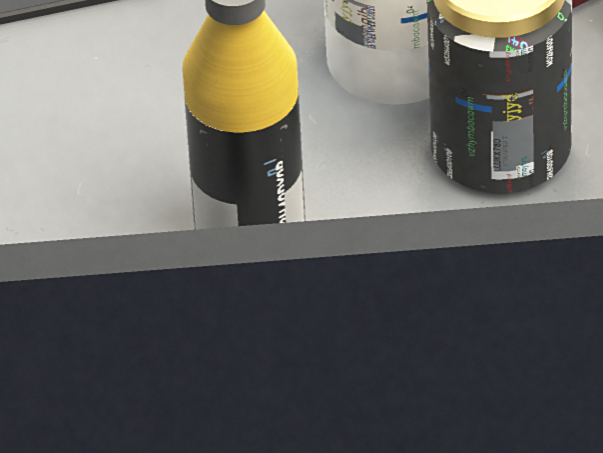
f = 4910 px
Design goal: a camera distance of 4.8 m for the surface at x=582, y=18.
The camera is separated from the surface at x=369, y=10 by 2.6 m.
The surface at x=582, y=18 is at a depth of 2.7 m.
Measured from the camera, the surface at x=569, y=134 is 2.6 m away.
